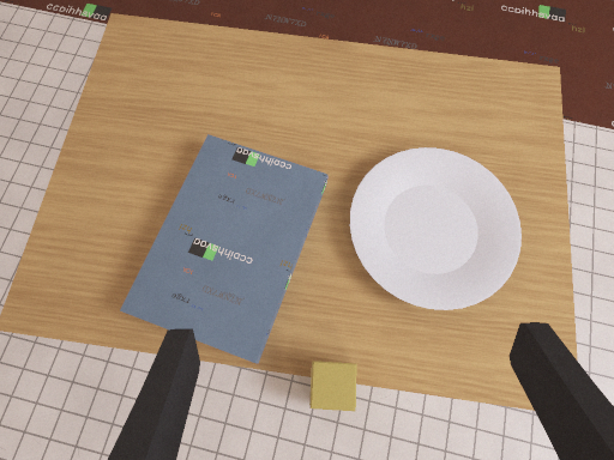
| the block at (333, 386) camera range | 349 millimeters |
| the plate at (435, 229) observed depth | 429 millimeters |
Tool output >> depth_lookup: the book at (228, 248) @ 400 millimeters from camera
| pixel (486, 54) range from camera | 1381 millimeters |
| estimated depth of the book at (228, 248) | 400 millimeters |
